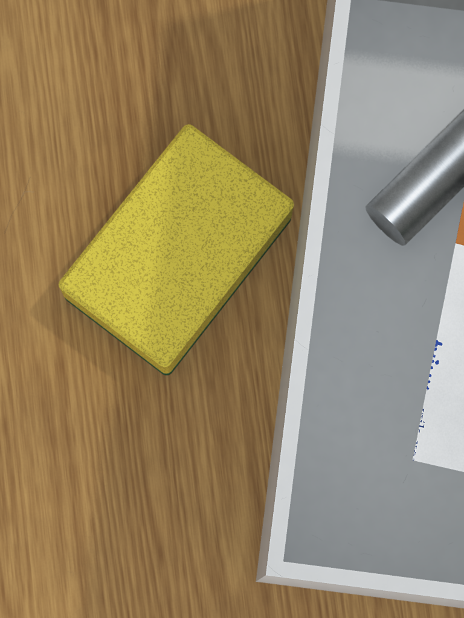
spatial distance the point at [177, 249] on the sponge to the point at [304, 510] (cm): 13.8
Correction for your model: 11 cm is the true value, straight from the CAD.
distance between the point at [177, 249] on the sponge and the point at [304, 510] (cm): 11
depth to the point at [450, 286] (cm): 50.9
